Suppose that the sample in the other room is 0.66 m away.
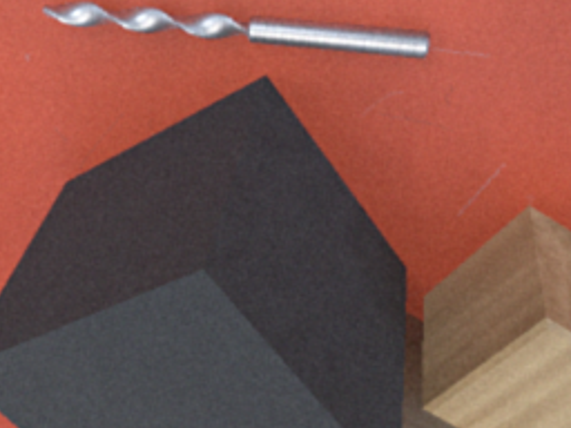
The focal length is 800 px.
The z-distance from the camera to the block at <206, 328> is 0.11 m.
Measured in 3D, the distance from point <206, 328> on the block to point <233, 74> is 0.05 m.
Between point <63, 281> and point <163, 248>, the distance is 0.02 m.
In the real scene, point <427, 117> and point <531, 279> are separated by 0.03 m, point to point.
